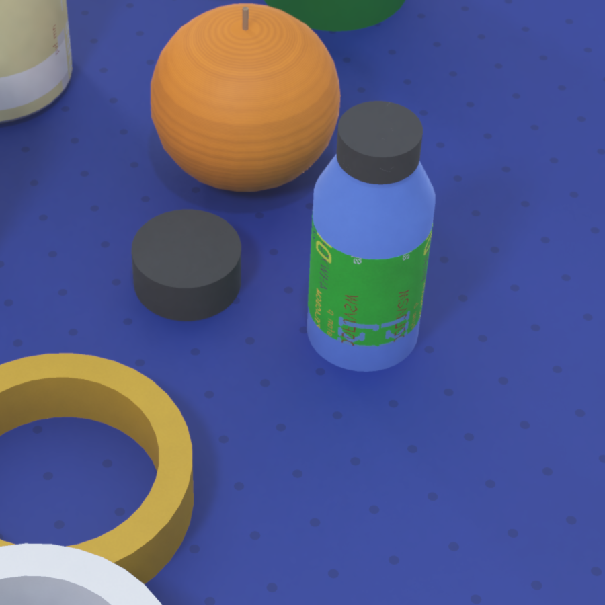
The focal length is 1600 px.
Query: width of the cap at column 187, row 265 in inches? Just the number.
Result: 1.7
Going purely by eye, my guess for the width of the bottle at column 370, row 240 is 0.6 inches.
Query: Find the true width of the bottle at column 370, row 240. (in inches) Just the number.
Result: 1.7
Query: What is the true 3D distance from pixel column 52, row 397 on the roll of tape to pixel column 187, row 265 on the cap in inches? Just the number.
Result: 3.2
